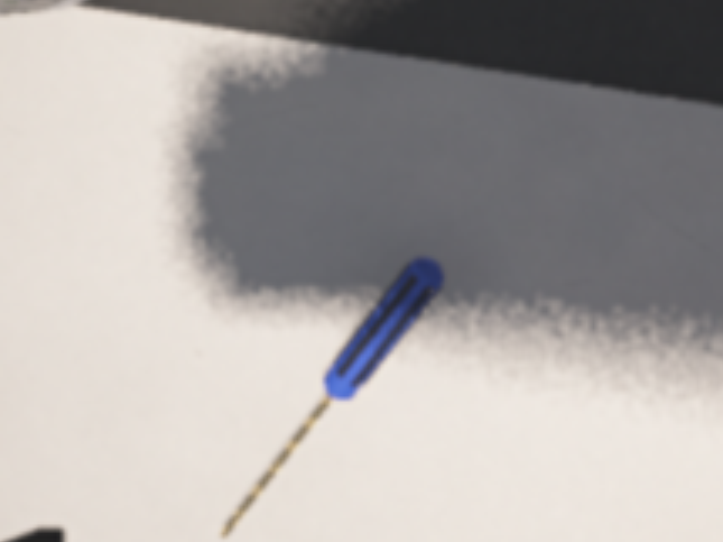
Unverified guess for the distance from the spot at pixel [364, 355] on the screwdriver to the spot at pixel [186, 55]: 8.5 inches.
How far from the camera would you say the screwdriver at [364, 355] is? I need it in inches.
14.5 inches
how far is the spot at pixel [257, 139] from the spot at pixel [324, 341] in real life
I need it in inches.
3 inches
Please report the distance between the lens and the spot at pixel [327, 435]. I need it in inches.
15.6 inches
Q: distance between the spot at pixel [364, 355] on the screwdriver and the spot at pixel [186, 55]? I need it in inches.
4.7 inches
